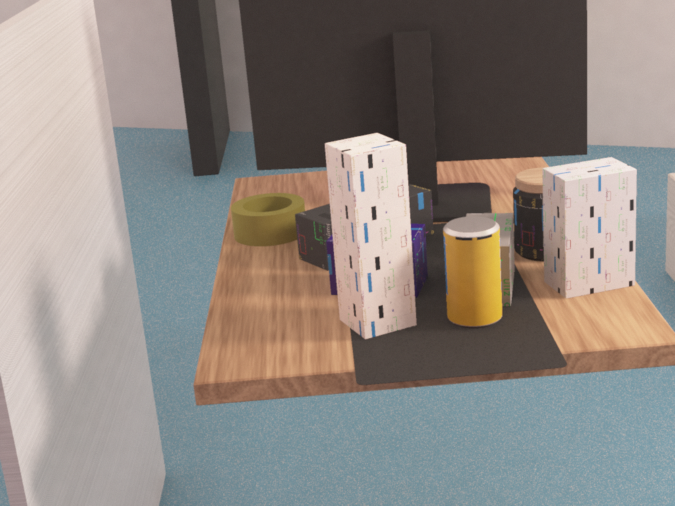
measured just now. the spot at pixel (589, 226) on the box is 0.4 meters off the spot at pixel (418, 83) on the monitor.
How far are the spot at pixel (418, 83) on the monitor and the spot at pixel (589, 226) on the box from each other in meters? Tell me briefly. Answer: The stated value is 0.4 meters.
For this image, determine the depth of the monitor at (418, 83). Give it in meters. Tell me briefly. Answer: That's 1.6 meters.
